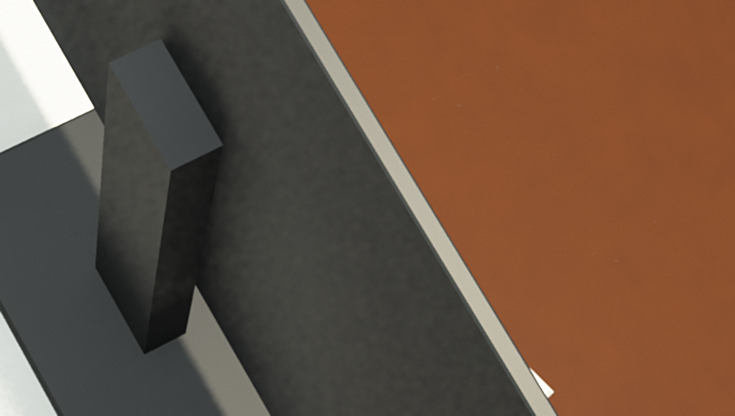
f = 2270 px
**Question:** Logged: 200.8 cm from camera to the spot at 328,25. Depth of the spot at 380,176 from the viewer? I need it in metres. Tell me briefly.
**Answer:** The camera sees the spot at 380,176 at a depth of 0.685 meters.

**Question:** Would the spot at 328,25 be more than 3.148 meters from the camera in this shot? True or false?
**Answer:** false

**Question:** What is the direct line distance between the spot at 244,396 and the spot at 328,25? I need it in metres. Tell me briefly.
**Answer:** The straight-line distance between the spot at 244,396 and the spot at 328,25 is 0.997 meters.

